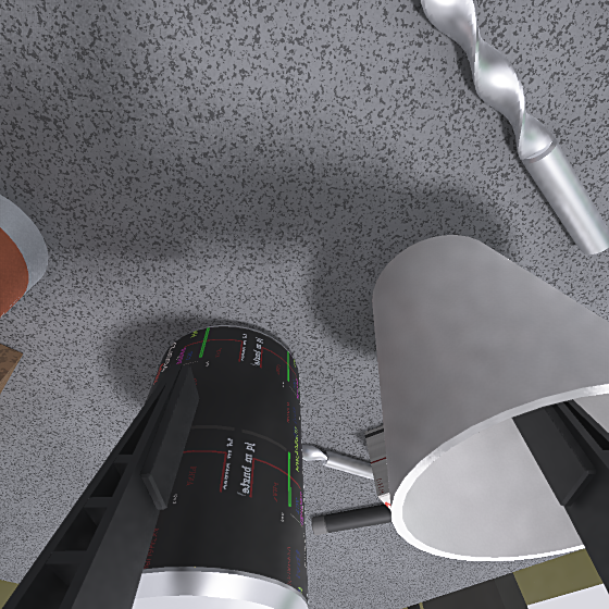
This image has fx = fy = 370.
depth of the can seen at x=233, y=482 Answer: About 117 mm from the camera.
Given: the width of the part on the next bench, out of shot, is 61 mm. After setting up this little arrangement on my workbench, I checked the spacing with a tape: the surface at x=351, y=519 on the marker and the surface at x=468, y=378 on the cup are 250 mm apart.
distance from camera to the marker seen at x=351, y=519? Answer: 288 mm.
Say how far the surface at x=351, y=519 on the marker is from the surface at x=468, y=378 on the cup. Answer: I get 250 mm.
